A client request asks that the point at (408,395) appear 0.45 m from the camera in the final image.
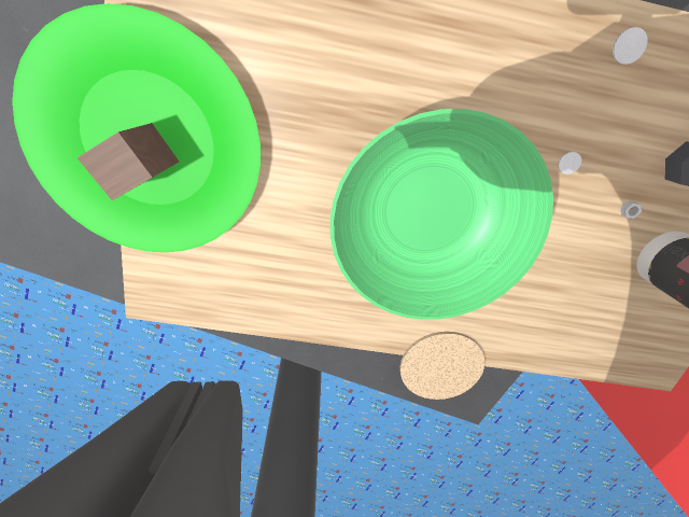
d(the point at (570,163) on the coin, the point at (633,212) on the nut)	0.079 m
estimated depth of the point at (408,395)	0.429 m
